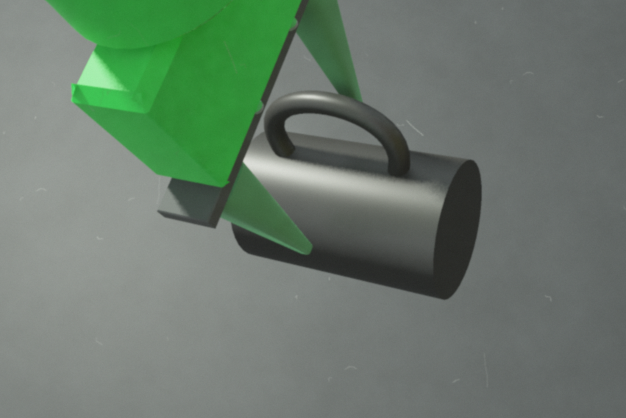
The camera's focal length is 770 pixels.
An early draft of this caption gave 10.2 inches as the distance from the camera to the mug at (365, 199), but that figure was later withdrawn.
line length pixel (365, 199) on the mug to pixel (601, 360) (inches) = 13.3
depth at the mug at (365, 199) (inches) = 13.5
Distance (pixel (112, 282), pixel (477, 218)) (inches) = 14.6
